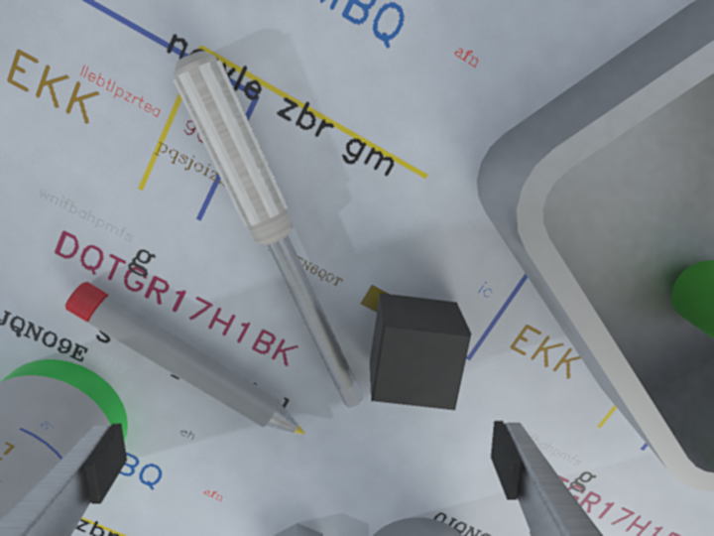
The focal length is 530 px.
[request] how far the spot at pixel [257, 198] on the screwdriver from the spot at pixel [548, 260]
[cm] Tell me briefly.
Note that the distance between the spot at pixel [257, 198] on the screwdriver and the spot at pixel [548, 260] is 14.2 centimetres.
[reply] It comes to 14.2 centimetres.
